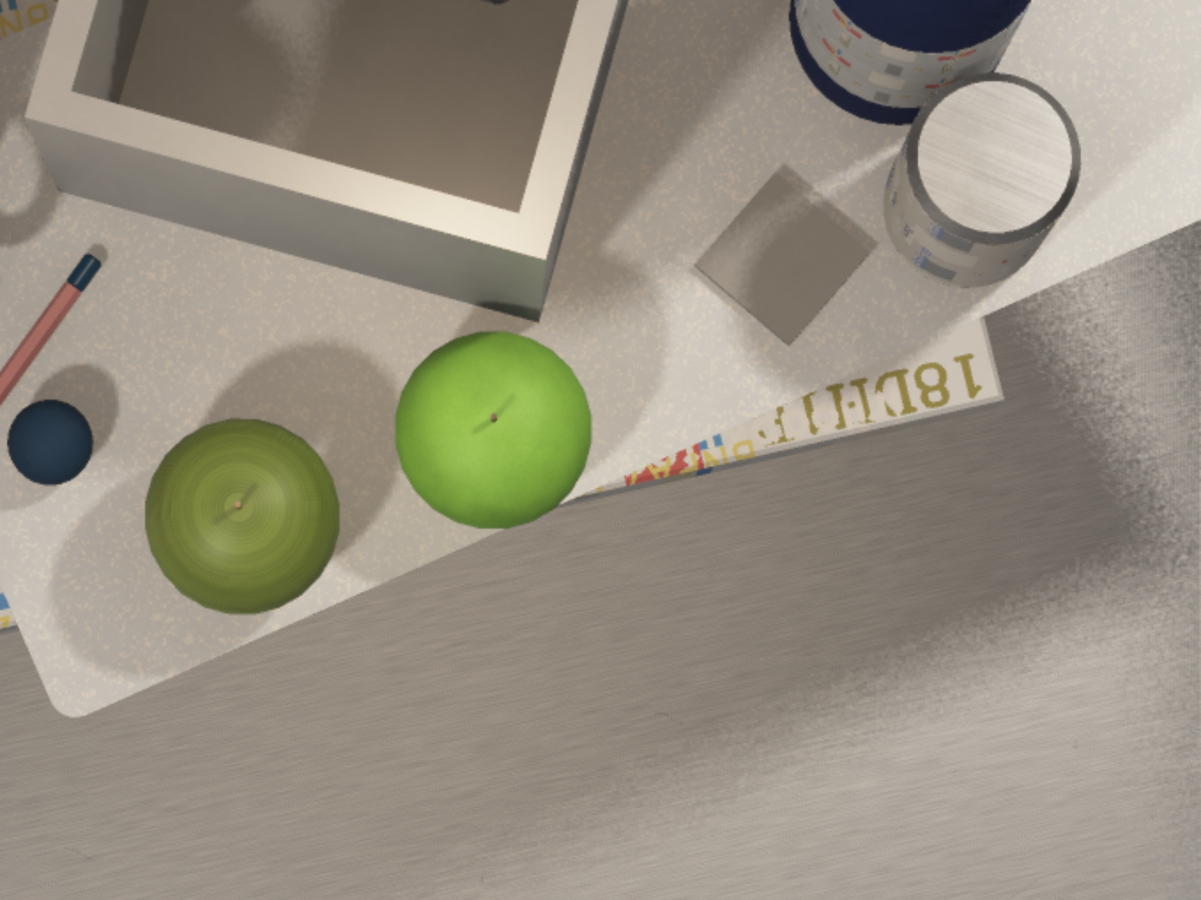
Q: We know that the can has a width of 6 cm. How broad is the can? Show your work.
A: Real size ≈ 6.0 cm (as stated)
Answer: 6.0 cm
